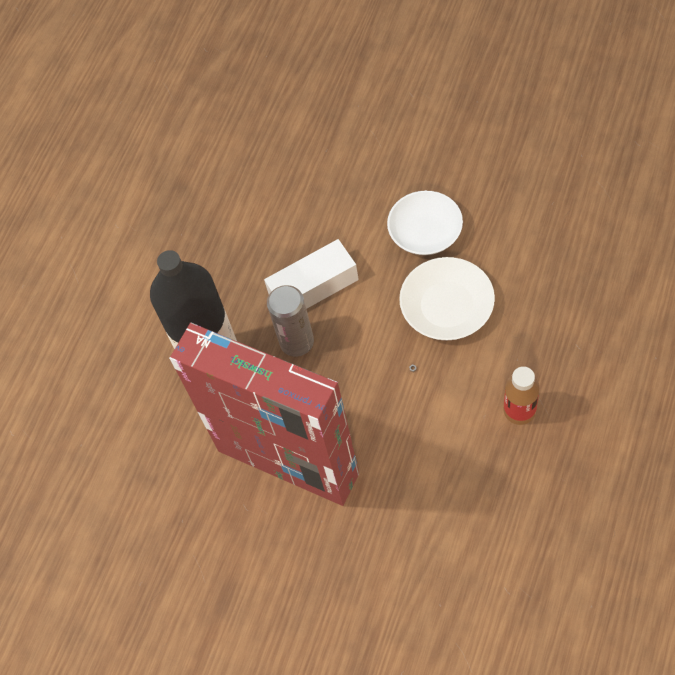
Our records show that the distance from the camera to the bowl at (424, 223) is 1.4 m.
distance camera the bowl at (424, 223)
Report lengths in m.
1.4 m
